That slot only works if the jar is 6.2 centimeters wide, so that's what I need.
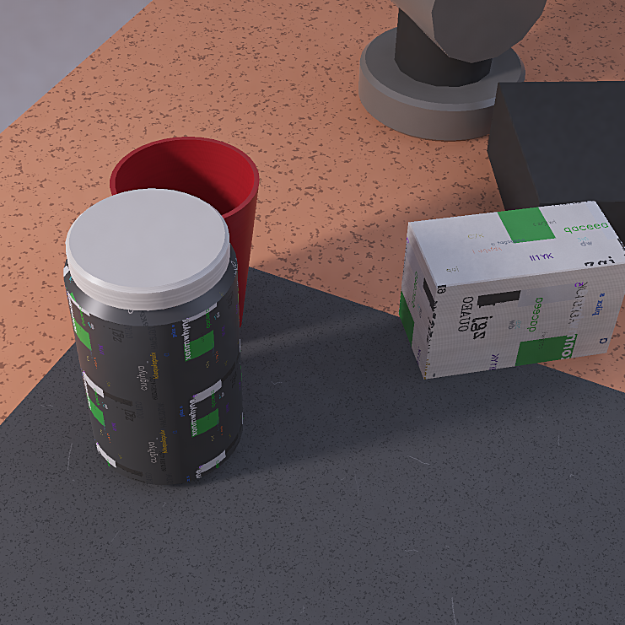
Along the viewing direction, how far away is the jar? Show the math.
Physical size ≈ 8.3 cm
Edges: (78, 351), (239, 321)
Size in the image = √((239 - 78)² + (351 - 321)²) = 164 px
Focal length ≈ 1070 px
Distance from the camera = focal length × physical size / size in the image = 1070 × 8.3 / 164 = 54.2 cm
